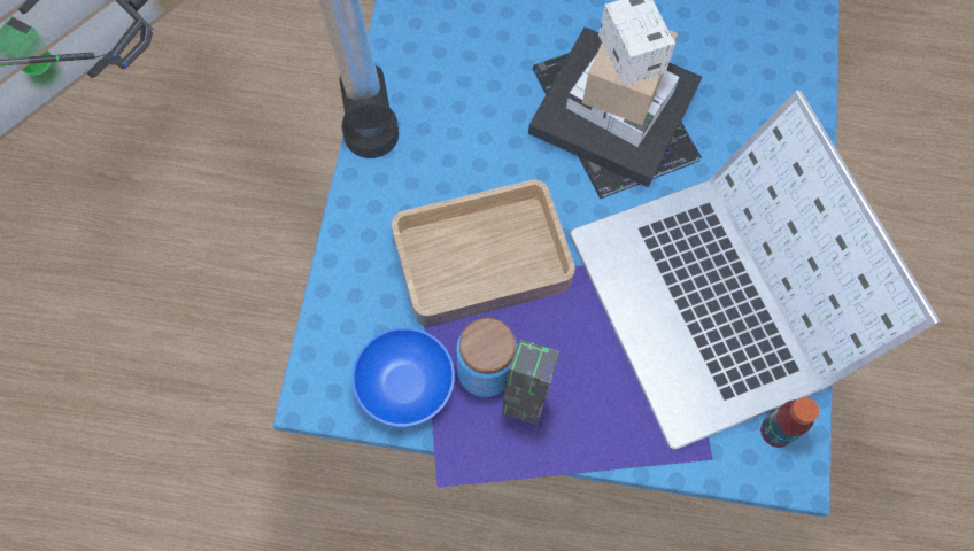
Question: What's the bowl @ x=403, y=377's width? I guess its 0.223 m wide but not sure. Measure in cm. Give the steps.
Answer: Depth ≈ 122.4 cm
Edges: (367, 412), (438, 341)
Apparent size = √((438 - 367)² + (412 - 341)²) = 100 px
Focal length ≈ 960 px
Physical size = depth × apparent size / focal length = 122.4 × 100 / 960 = 12.8 cm
